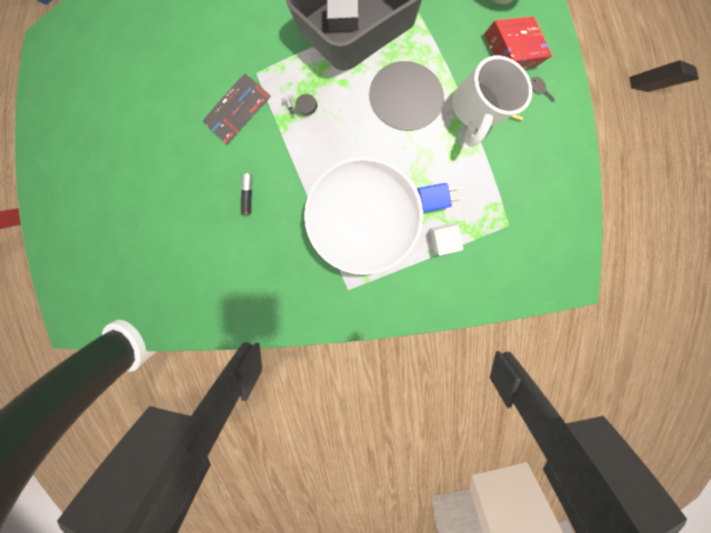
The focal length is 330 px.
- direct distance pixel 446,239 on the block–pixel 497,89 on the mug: 0.2m.
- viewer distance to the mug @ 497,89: 0.34m.
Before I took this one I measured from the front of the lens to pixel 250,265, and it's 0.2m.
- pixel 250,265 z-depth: 0.2m.
